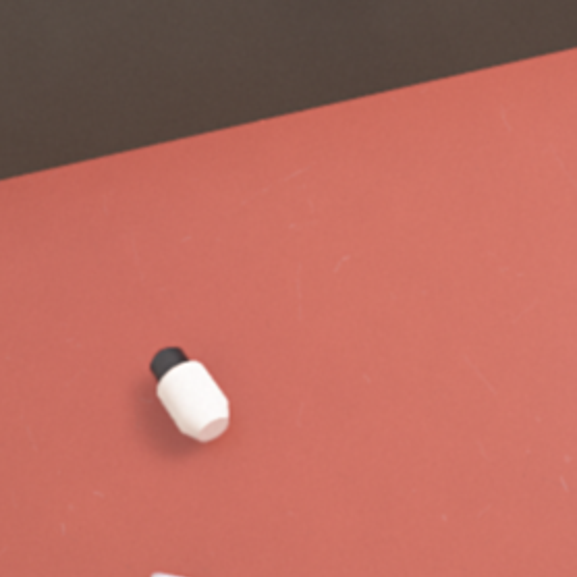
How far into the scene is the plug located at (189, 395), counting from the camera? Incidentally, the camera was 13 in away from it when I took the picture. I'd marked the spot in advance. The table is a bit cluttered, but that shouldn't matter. 13 in
